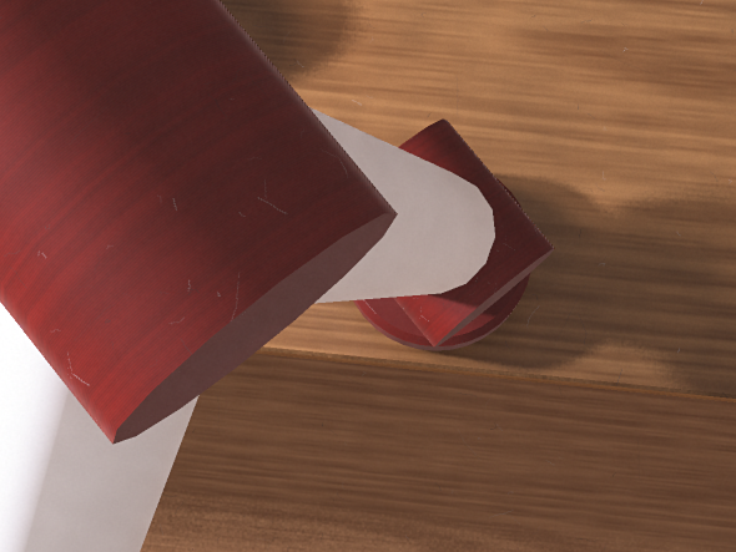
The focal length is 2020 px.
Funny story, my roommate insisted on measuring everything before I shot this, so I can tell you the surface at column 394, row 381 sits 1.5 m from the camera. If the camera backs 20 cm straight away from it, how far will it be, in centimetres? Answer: 170 cm
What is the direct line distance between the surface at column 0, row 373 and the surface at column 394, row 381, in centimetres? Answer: 115.2 cm
